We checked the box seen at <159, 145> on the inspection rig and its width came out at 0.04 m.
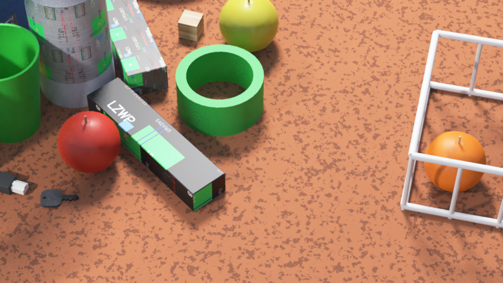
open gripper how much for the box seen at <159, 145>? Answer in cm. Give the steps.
True span: about 4.0 cm, as given
Answer: 4.0 cm
